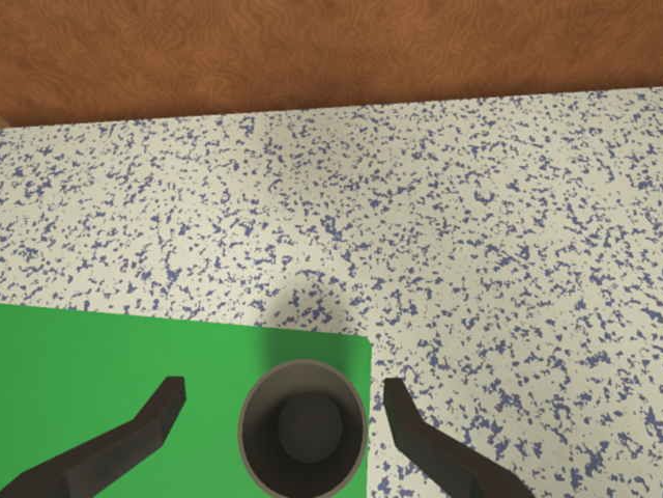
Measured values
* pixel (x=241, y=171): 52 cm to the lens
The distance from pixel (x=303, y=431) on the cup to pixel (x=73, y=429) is 25 cm.
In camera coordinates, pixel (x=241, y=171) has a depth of 52 cm.
